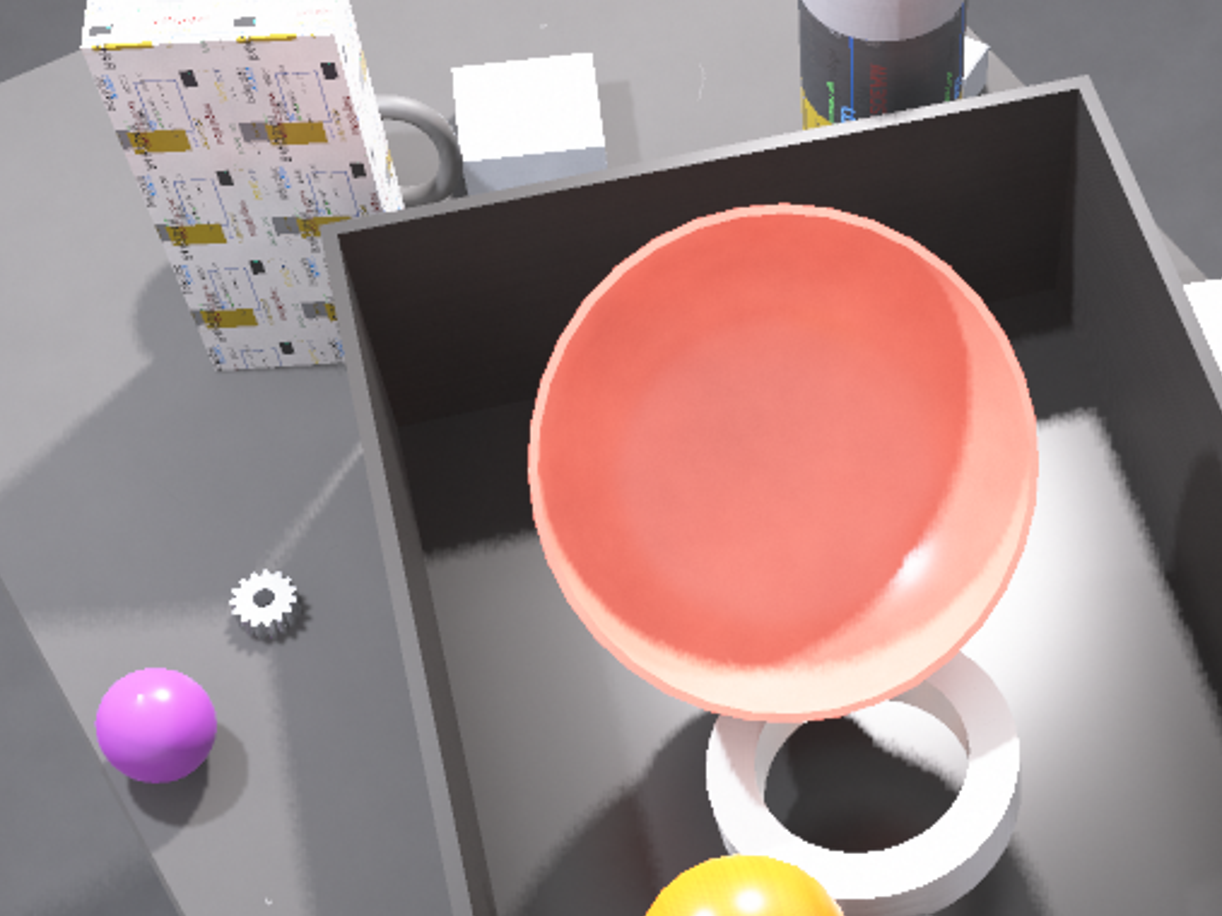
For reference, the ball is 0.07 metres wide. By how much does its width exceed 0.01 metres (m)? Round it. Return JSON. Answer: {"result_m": 0.06}
